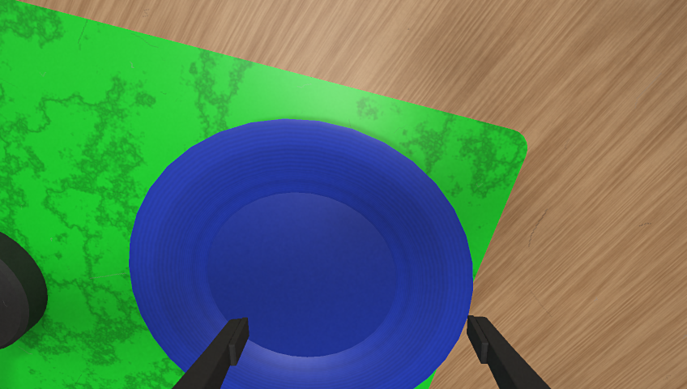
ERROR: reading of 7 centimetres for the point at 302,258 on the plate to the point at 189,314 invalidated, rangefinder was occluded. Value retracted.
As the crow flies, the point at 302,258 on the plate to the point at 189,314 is 9 centimetres.
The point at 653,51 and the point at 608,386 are 22 centimetres apart.
